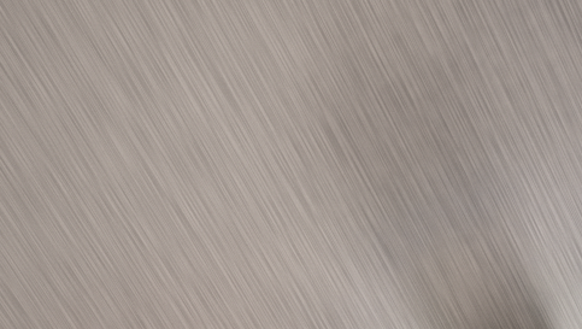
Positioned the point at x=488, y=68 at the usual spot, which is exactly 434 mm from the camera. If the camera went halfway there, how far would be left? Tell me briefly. It works out to 217 mm.
